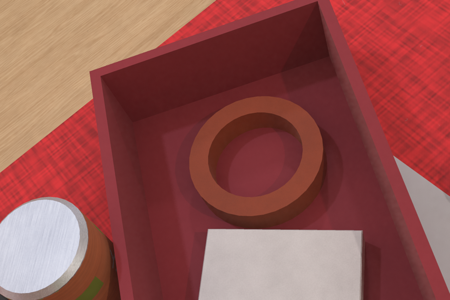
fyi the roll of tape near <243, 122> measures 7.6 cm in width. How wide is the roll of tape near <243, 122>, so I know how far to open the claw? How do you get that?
True span = 7.6 cm (given)
There's nothing to calculate: the width is 7.6 cm.
